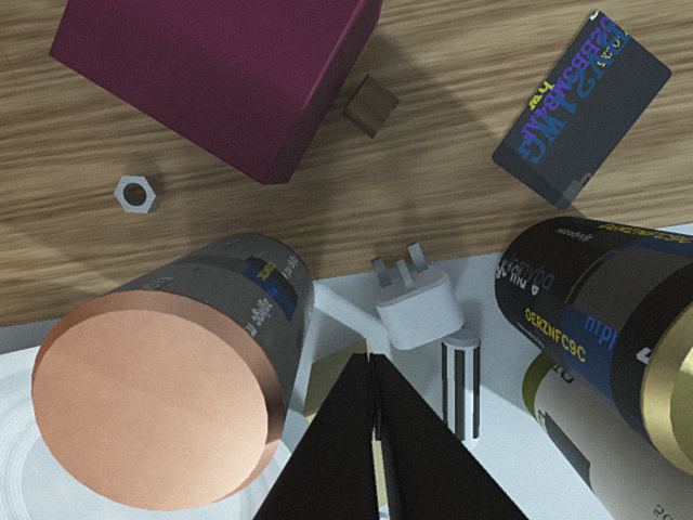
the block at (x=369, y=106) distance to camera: 0.16 metres
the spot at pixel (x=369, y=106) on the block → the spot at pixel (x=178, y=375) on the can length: 0.14 metres
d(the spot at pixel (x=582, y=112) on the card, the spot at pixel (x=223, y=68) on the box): 0.18 metres
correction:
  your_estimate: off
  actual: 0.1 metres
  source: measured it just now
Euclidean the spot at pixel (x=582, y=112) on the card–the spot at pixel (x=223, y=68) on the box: 0.1 metres
